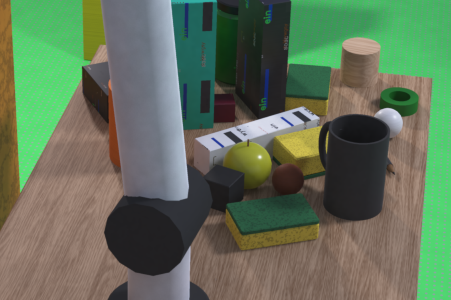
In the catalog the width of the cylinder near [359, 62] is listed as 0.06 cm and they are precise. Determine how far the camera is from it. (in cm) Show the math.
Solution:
0.06 cm can't be right, so I'll go by the picture.
Real size ≈ 5.8 cm
Edges: (340, 61), (379, 64)
Size in pixels = √((379 - 340)² + (64 - 61)²) = 39 px
Focal length ≈ 1410 px
Distance from the camera = focal length × real size / size in pixels = 1410 × 5.8 / 39 = 209.7 cm
